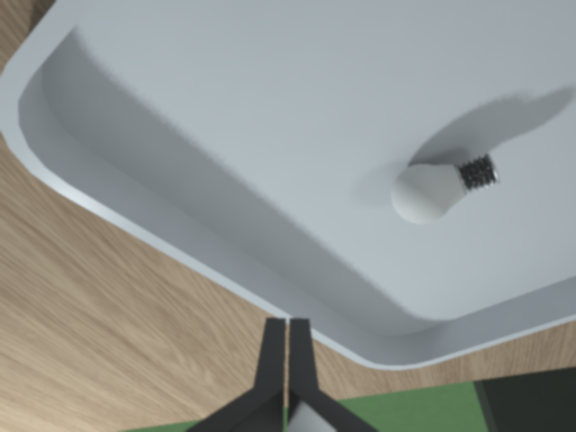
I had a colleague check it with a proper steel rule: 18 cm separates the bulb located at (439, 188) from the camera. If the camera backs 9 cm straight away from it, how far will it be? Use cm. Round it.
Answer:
27 cm.
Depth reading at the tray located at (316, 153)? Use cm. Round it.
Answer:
19 cm.
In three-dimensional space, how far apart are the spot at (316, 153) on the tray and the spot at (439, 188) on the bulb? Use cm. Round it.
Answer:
5 cm.
